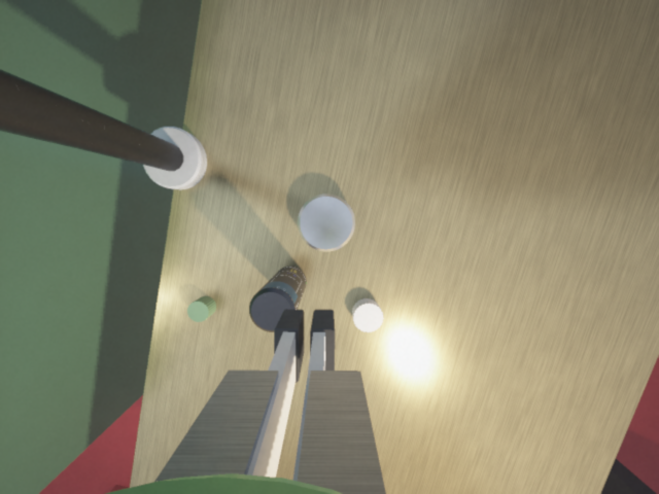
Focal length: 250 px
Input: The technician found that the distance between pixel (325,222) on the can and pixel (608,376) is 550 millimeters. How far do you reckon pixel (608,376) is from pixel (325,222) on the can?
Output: From pixel (325,222) on the can to pixel (608,376) it is 550 millimeters.
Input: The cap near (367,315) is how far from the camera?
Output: The distance from the camera to the cap near (367,315) is 403 millimeters.
